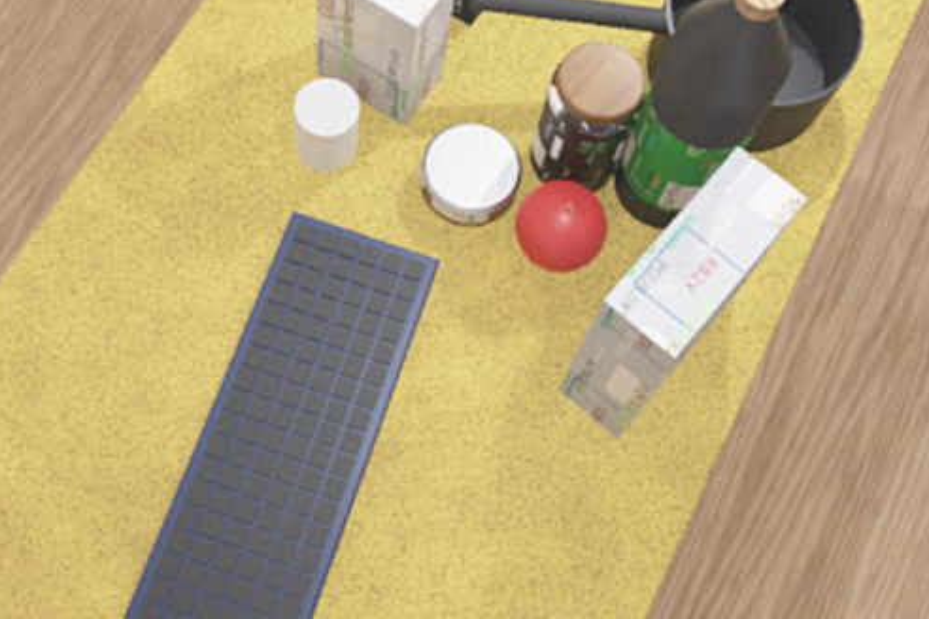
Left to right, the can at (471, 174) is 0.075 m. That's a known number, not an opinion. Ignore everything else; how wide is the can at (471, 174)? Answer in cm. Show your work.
True size = 7.5 cm, as given
So the width is 7.5 cm.
